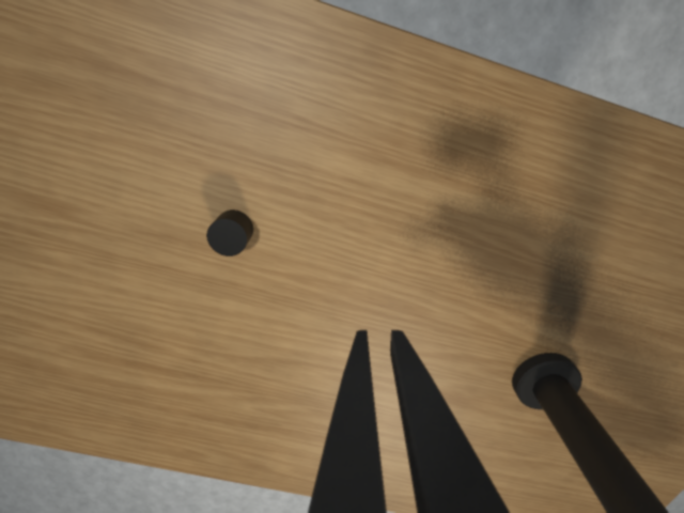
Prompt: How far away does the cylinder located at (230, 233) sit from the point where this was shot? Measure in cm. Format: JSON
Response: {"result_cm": 41}

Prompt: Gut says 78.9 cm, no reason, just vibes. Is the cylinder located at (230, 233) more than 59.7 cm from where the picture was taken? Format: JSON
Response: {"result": false}

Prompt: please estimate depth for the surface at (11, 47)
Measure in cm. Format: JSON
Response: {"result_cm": 36.6}

